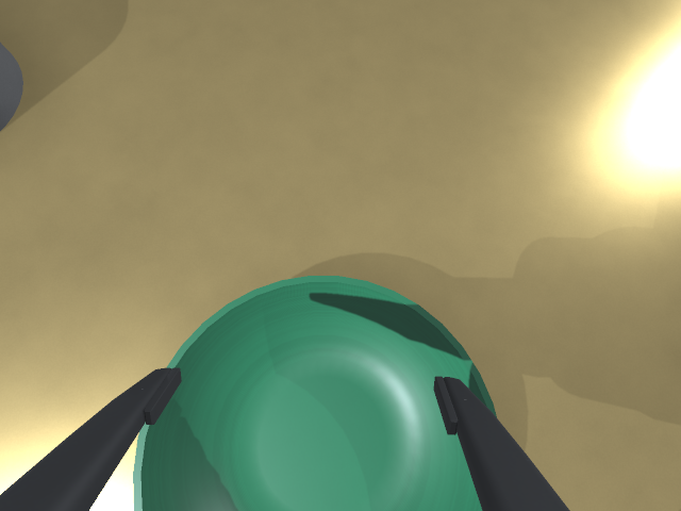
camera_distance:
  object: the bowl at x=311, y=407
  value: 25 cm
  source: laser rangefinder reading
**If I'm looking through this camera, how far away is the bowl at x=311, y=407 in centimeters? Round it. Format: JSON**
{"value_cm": 25}

